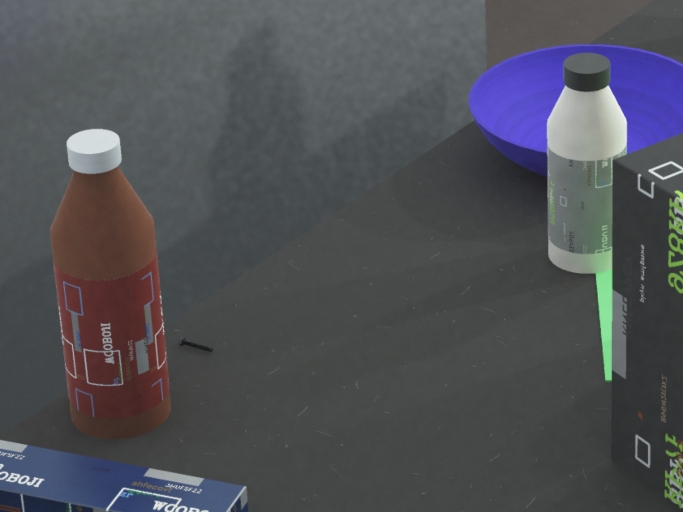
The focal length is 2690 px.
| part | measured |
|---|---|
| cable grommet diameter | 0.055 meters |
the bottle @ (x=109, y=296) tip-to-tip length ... 0.2 meters
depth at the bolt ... 1.7 meters
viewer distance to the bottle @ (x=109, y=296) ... 1.6 meters
